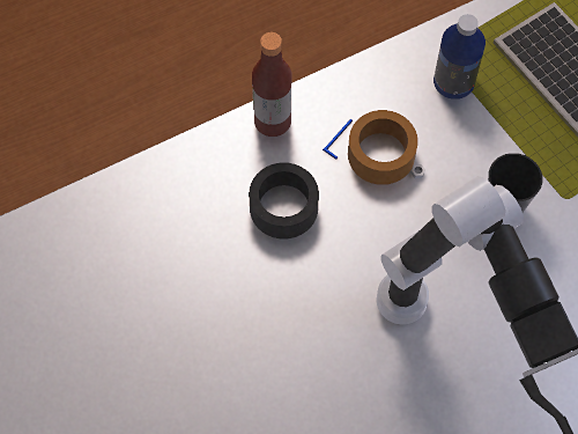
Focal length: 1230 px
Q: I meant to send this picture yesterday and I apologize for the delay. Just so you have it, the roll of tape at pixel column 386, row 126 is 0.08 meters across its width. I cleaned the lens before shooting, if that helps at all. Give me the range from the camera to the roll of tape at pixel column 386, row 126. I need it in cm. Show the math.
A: Real size ≈ 8.0 cm (as stated)
Edges: (348, 142), (415, 152)
Apparent size = √((415 - 348)² + (152 - 142)²) = 68 px
Distance = focal length · real size / apparent size = 1230 · 8.0 / 68 = 144.7 cm
